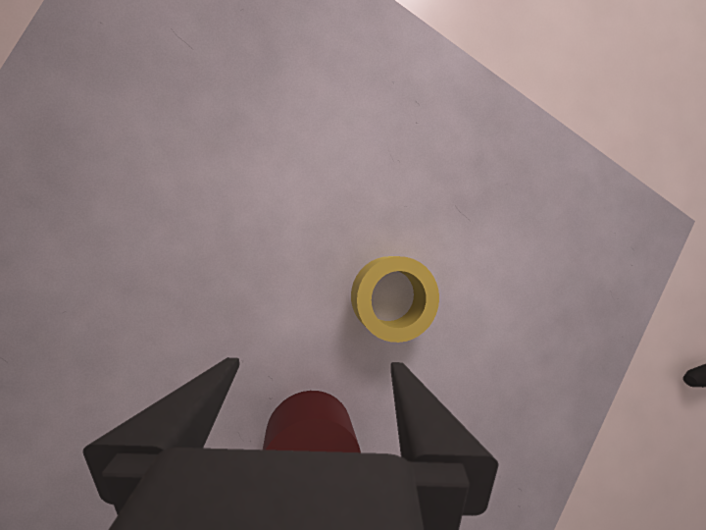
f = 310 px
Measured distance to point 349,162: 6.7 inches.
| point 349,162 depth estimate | 6.7 inches |
